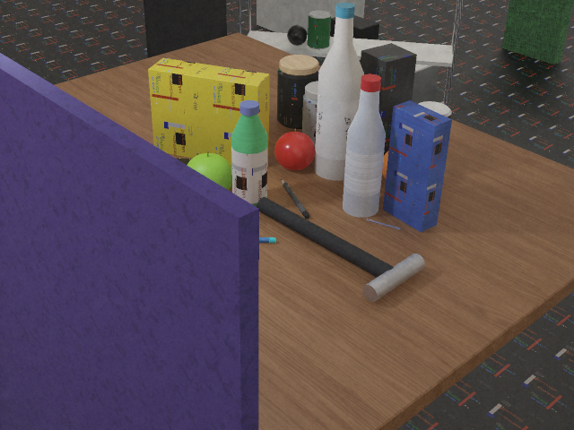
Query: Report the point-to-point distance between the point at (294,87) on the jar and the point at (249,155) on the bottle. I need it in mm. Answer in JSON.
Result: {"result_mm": 314}
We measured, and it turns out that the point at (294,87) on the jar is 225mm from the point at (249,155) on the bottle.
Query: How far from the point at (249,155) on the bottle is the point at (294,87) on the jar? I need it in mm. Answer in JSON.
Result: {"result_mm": 225}
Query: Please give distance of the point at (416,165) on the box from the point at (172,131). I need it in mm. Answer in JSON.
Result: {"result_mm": 335}
